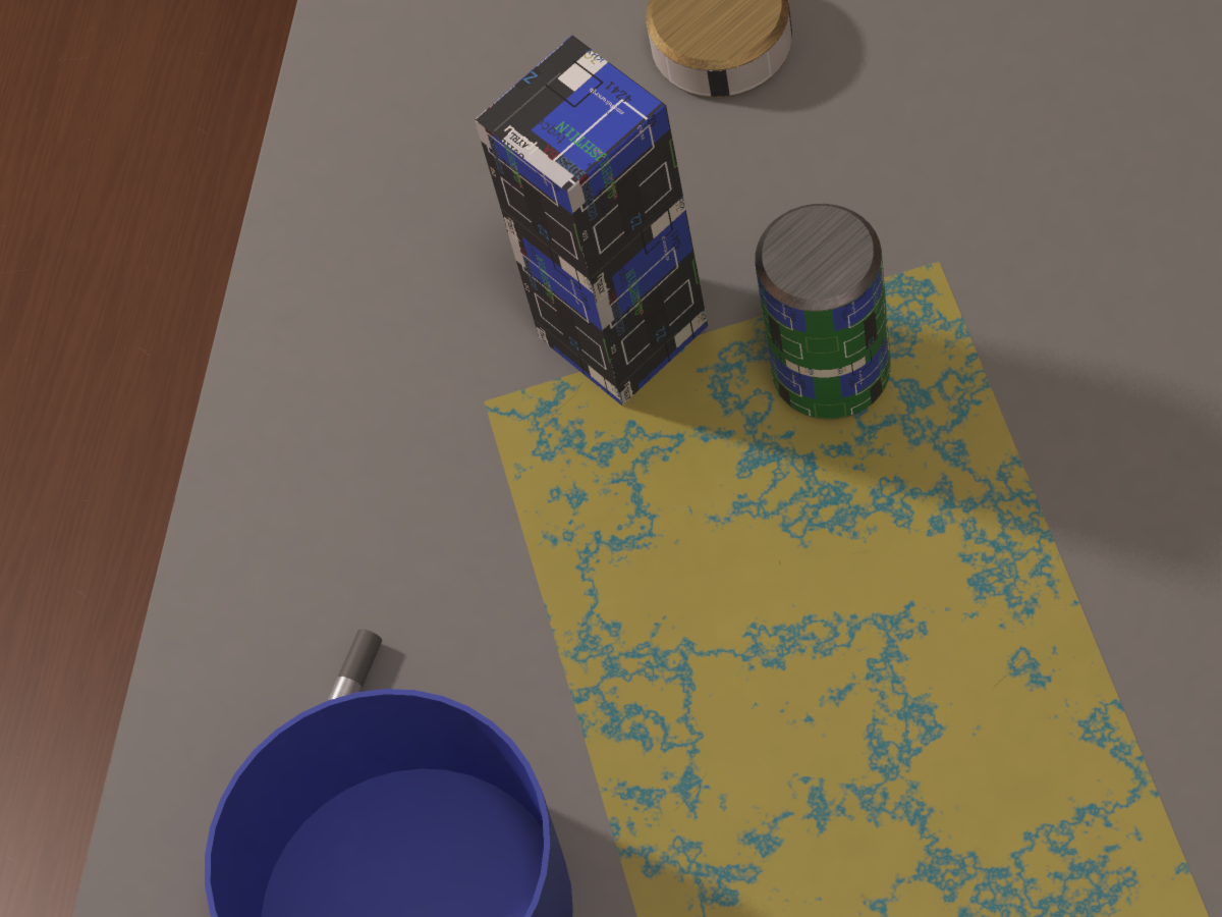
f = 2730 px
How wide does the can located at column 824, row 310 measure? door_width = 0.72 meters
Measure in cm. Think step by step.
Depth ≈ 143.4 cm
Edge pixels: (764, 318), (885, 304)
Size in pixels = √((885 - 764)² + (318 - 304)²) = 122 px
True size = depth · size in pixels / focal length = 143.4 · 122 / 2730 = 6.4 cm
